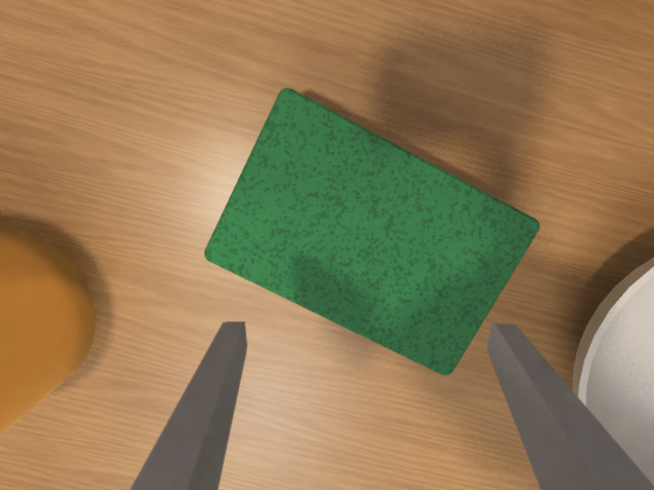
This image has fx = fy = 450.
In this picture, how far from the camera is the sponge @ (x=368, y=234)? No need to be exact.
approximately 17 centimeters
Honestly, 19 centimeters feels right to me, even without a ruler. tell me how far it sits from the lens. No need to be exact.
approximately 17 centimeters
